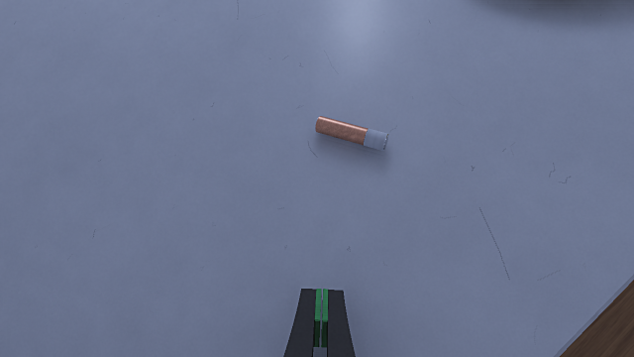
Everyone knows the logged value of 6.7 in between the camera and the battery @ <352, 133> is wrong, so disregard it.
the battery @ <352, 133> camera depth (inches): 7.7
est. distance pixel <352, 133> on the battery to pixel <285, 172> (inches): 1.8
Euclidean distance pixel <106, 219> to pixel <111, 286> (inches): 1.7
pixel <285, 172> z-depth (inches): 7.8
